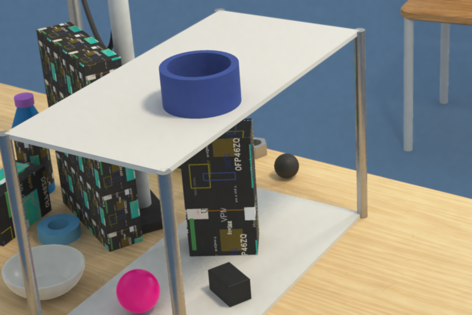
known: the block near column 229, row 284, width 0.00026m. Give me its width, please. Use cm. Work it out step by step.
0.00026m can't be right, so I'll go by the picture.
Distance from the camera ≈ 141.4 cm
Opposite edges: (218, 297), (240, 271)
Apparent span = √((240 − 218)² + (297 − 271)²) = 34 px
Focal length ≈ 1080 px
True span = distance from the camera × apparent span / focal length = 141.4 × 34 / 1080 = 4.5 cm
